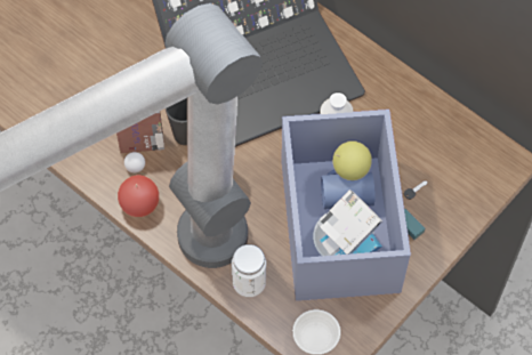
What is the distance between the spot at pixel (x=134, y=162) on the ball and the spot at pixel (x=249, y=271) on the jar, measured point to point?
0.35 m.
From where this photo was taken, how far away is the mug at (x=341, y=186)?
2.51 m.
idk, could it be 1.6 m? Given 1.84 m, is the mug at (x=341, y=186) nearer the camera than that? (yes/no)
No.
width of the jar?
0.06 m.
